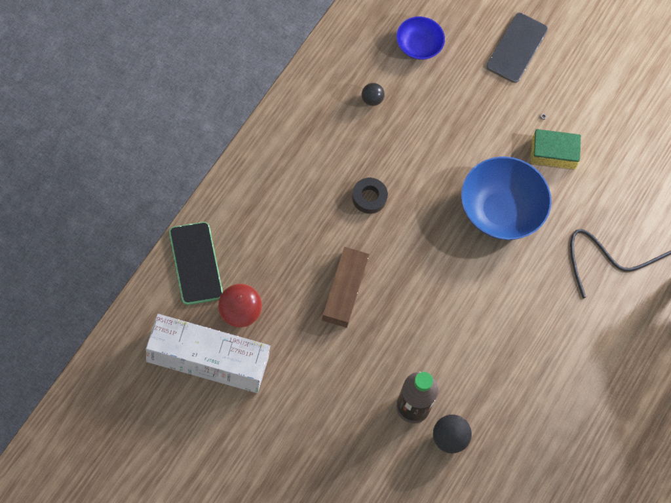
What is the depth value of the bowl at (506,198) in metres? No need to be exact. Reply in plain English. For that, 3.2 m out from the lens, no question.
3.2 m.
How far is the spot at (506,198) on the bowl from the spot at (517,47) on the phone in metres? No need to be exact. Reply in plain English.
Straight line: 0.3 m.
